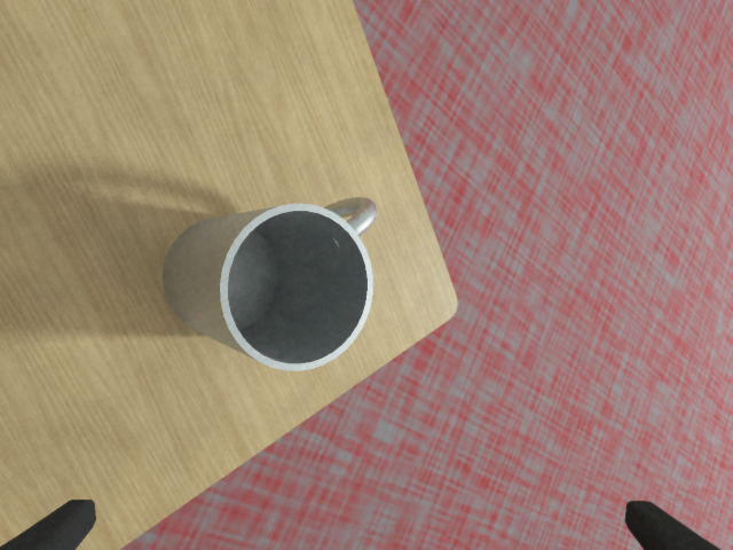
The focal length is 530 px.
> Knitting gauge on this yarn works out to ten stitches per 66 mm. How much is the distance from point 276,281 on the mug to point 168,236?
68 mm
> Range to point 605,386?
519 mm
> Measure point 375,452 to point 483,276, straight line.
161 mm
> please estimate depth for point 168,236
294 mm
